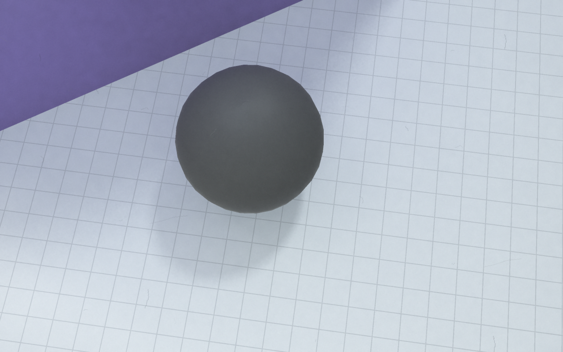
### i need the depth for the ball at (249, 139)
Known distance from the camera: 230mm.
230mm

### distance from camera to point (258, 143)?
230mm

